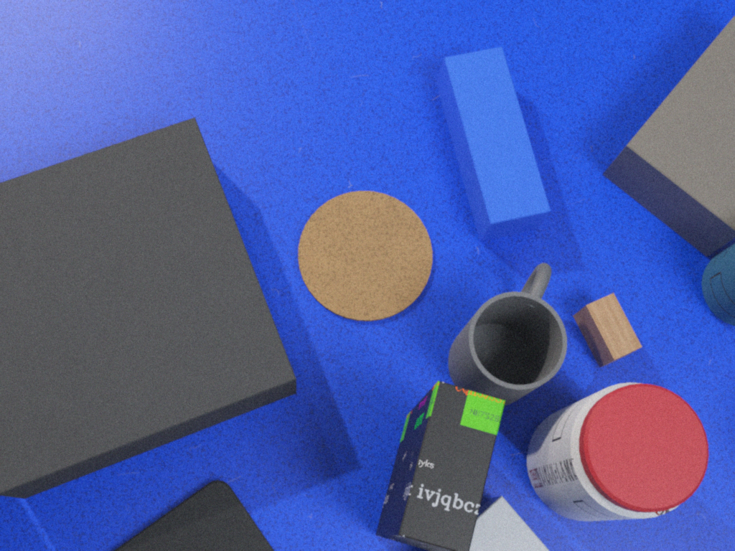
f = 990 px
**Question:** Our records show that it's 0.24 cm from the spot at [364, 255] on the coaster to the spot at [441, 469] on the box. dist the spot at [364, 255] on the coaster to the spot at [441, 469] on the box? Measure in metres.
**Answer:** That 0.24 cm doesn't fit this picture. I'd estimate 0.239 m.

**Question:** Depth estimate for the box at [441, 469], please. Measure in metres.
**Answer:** 0.55 m

